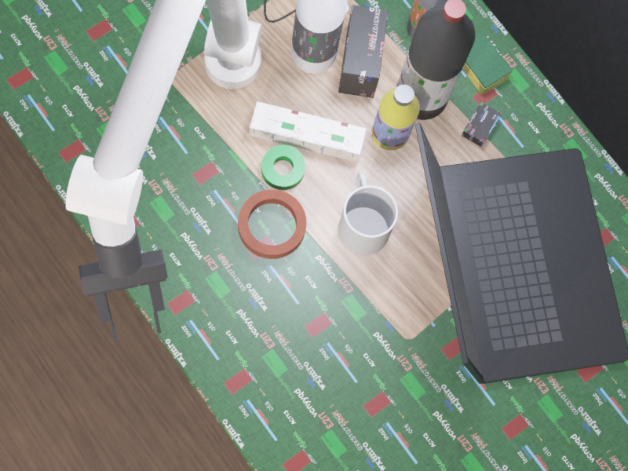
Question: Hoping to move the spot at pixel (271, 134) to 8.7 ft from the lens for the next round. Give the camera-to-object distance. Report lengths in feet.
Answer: 6.6

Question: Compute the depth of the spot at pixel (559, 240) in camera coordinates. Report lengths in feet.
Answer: 6.6

